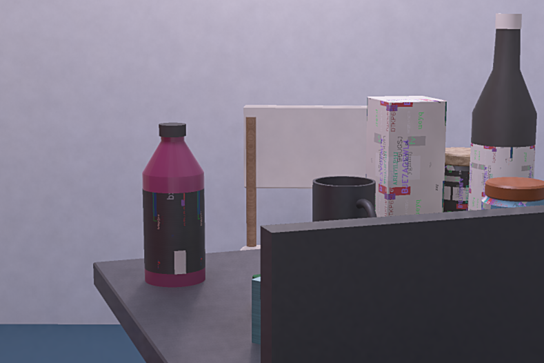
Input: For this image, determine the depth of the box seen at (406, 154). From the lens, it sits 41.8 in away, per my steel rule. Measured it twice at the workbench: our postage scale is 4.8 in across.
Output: 41.8 in
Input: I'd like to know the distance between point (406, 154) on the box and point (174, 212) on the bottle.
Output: approximately 10.1 in
